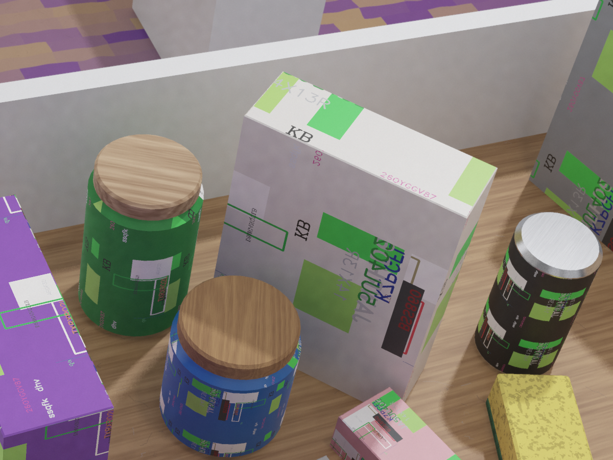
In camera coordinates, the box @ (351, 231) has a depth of 945 mm.
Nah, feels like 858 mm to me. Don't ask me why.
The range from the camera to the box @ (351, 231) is 945 mm.
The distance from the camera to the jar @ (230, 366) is 920 mm.
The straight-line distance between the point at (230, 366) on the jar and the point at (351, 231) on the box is 121 mm.
